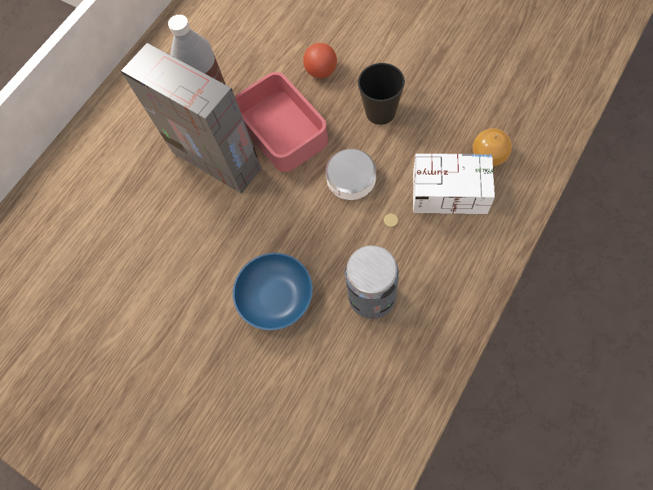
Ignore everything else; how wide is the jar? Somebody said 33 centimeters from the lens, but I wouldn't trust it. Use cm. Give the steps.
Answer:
Depth ≈ 77.0 cm
Opposite edges: (346, 281), (397, 281)
Size in the image = 397 - 346 = 51 px
Focal length ≈ 570 px
Real size = depth · size in the image / focal length = 77.0 · 51 / 570 = 6.9 cm
